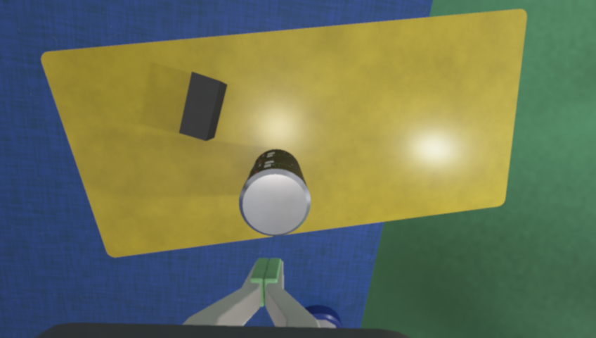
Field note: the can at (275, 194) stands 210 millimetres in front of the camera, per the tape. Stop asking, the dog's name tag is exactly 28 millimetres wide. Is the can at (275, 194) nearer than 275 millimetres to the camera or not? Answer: Yes
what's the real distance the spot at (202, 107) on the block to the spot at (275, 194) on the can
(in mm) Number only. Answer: 141
